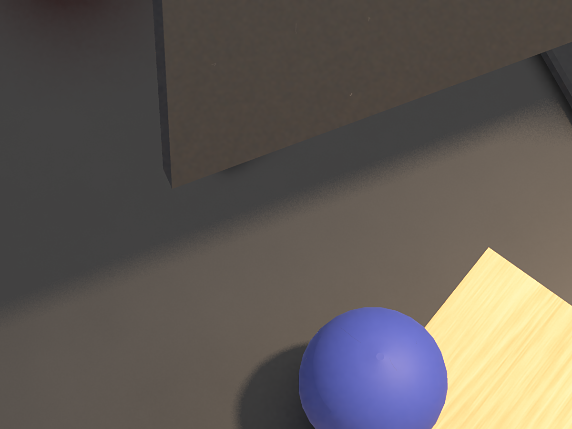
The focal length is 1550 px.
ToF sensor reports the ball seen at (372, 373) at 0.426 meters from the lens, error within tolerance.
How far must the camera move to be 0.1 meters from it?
That comes to 0.326 meters.

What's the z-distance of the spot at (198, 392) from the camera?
Along the camera's viewing axis, the spot at (198, 392) is 0.466 meters out.

